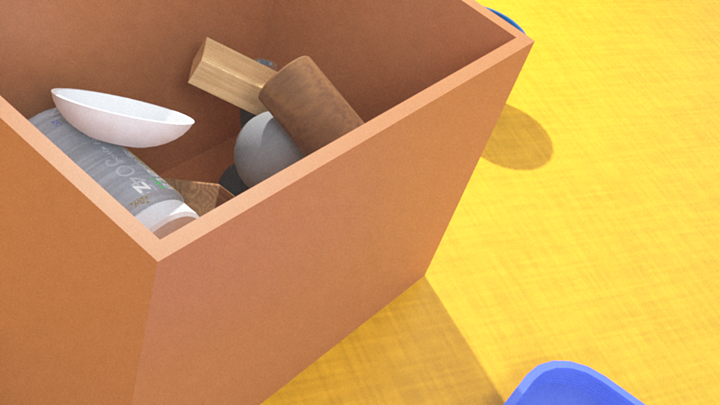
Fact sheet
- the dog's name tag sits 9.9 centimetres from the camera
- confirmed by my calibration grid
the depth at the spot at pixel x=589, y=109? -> About 96.2 centimetres
